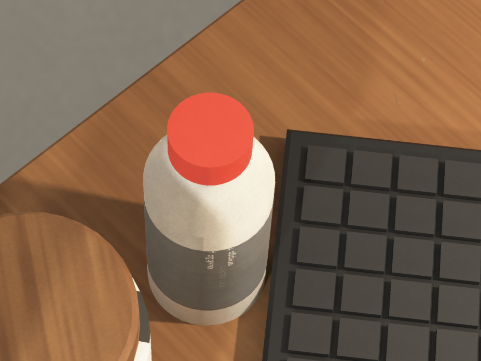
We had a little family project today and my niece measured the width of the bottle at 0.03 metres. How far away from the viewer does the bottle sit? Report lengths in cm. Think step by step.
Physical size = 3.0 cm (from the question)
Edge pixels: (144, 209), (272, 209)
Size in the image = 272 − 144 = 128 px
Focal length ≈ 1570 px
Distance from the camera = focal length × physical size / size in the image = 1570 × 3.0 / 128 = 36.8 cm
